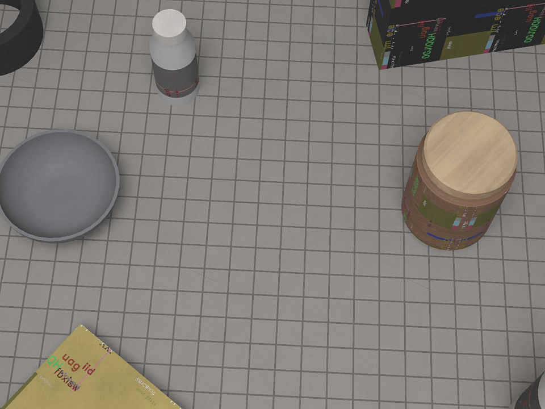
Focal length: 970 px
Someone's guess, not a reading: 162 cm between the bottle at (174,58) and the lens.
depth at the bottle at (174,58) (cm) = 88
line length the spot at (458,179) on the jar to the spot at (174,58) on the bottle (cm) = 28
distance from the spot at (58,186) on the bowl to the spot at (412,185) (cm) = 33
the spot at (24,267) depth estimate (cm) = 88
